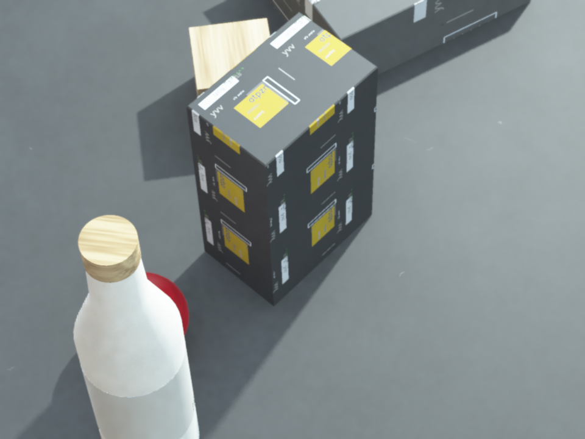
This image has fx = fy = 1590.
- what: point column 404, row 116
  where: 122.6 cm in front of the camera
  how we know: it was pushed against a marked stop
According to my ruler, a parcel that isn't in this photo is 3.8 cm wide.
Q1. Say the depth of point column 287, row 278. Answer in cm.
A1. around 112.3 cm

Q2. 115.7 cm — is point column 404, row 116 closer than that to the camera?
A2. no

